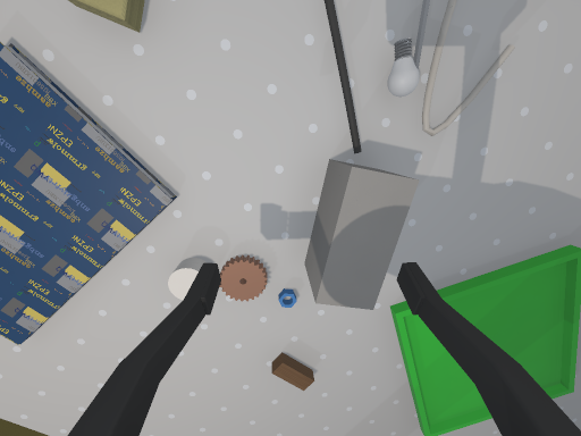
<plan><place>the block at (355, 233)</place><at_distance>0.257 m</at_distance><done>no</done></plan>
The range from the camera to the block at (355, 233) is 0.163 m.
